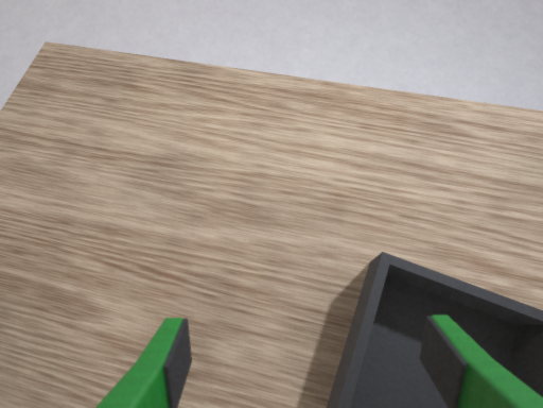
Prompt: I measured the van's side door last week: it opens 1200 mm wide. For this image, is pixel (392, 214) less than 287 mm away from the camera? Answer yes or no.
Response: yes

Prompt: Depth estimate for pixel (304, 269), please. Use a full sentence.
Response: Measured from the camera, pixel (304, 269) is 178 mm away.

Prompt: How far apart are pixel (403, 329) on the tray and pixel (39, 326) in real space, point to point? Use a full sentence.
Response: The distance from pixel (403, 329) on the tray to pixel (39, 326) is 200 mm.

